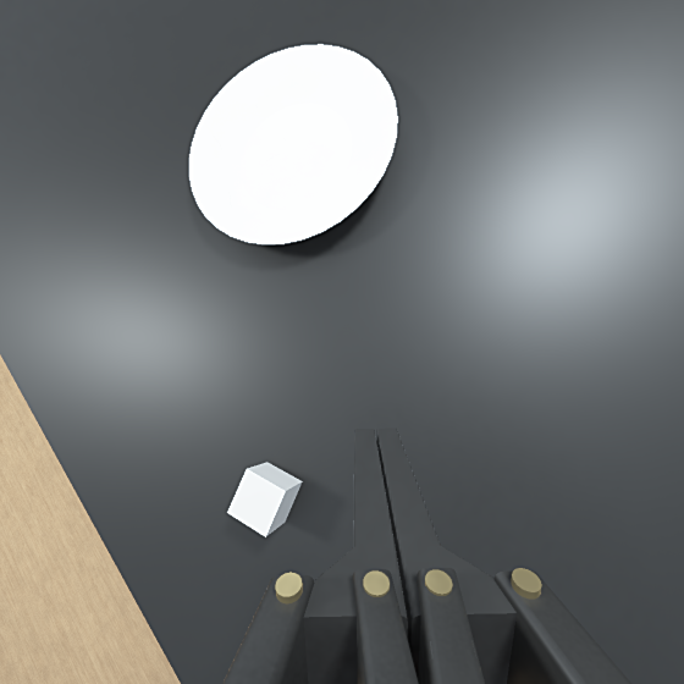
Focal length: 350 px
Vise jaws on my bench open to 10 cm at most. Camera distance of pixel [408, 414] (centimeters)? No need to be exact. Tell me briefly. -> Looks like 26 cm.
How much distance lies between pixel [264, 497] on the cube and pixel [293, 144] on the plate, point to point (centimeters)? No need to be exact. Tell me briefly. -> I get 30 cm.
